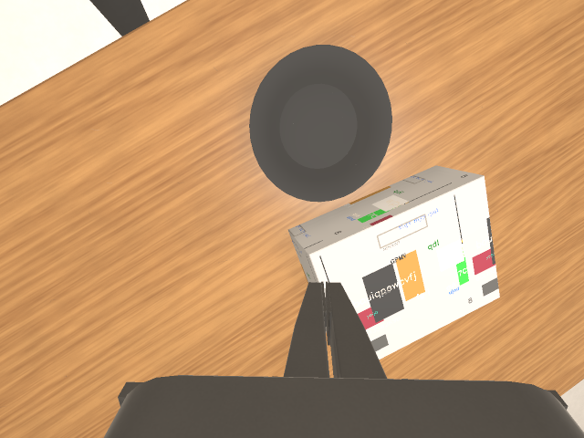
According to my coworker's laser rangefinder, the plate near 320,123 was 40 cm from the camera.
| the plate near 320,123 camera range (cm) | 40 |
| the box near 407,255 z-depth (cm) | 39 |
